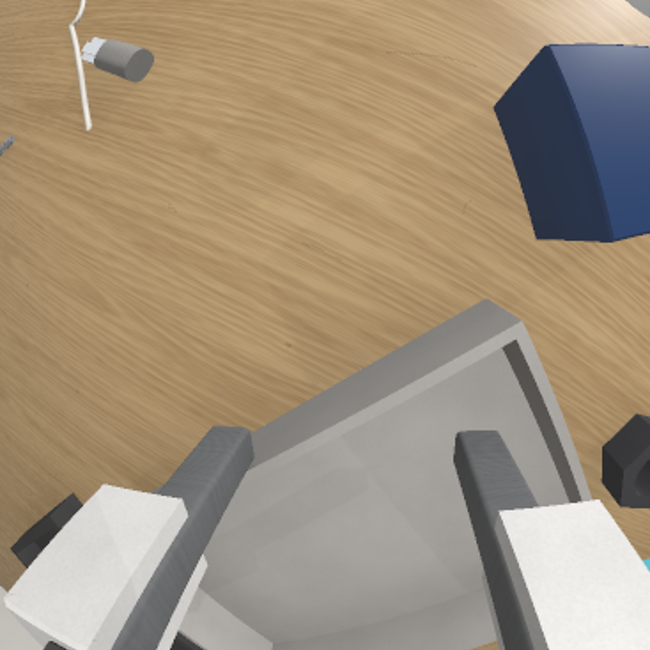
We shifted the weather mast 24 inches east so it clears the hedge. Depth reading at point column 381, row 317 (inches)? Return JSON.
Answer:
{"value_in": 5.1}
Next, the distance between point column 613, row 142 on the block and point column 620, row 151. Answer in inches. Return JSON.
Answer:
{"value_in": 0.1}
